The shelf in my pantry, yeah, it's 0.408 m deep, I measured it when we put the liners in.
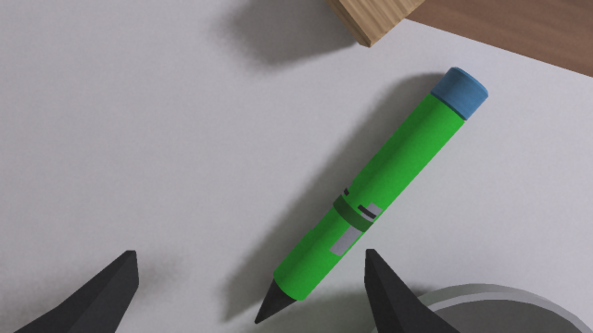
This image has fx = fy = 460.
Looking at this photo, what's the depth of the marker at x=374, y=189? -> 0.166 m
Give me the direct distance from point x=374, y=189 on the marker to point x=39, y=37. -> 0.131 m
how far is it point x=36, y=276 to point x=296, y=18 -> 0.149 m
